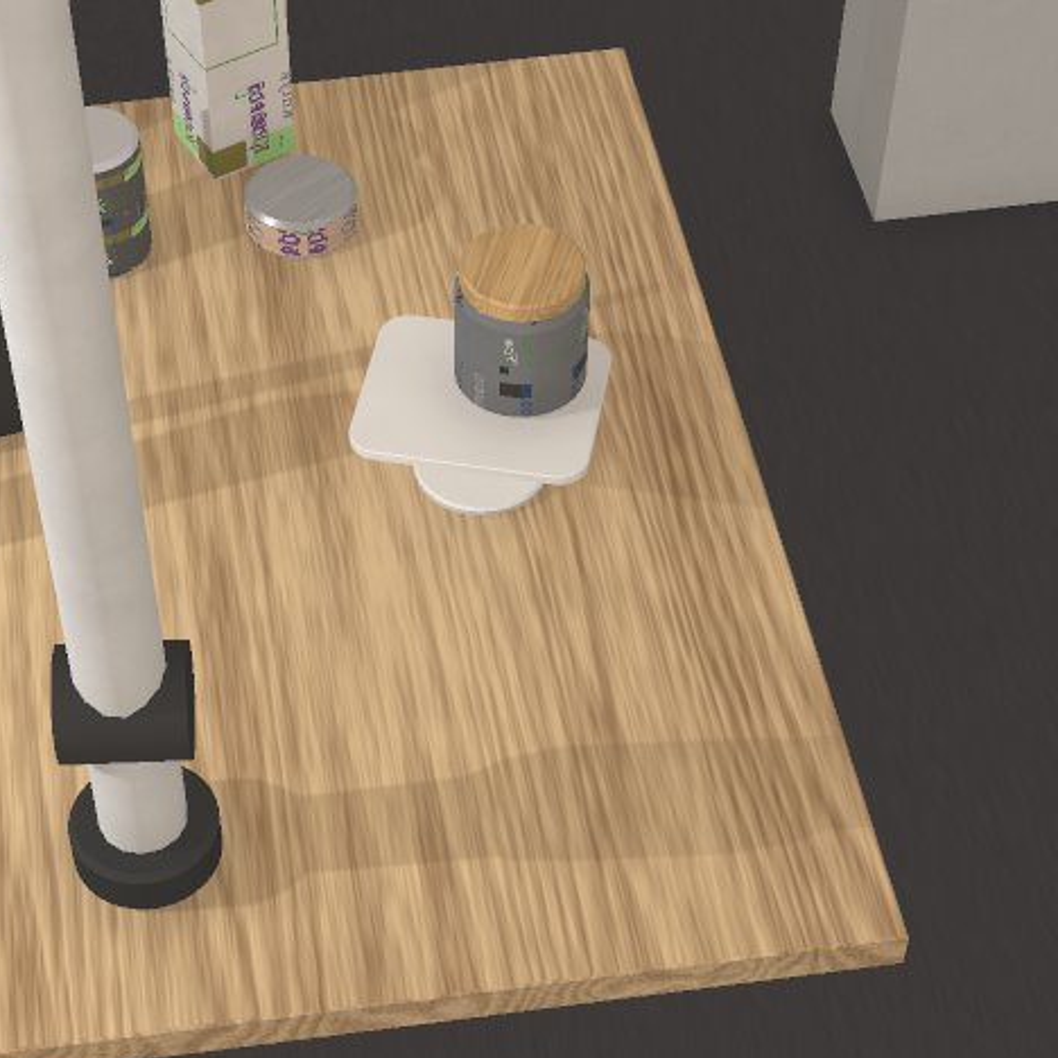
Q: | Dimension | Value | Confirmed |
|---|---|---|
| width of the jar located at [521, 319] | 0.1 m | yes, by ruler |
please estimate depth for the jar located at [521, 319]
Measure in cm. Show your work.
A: Physical size ≈ 10.0 cm (given)
Edges: (455, 321), (588, 321)
Size in the image = 588 - 455 = 133 px
Focal length ≈ 2580 px
Depth = focal length × physical size / size in the image = 2580 × 10.0 / 133 = 194.0 cm
